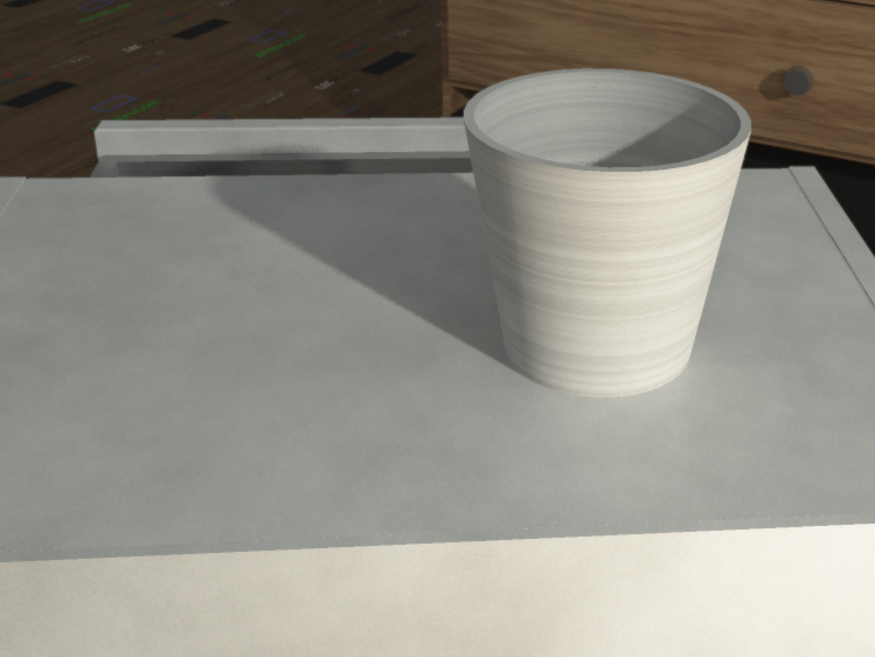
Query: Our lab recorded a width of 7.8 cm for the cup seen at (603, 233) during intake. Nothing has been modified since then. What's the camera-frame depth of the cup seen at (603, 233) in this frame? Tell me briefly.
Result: The depth of the cup seen at (603, 233) is 40.7 cm.
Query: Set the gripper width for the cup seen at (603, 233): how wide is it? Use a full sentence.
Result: The span of the cup seen at (603, 233) from edge to edge is 7.8 cm.
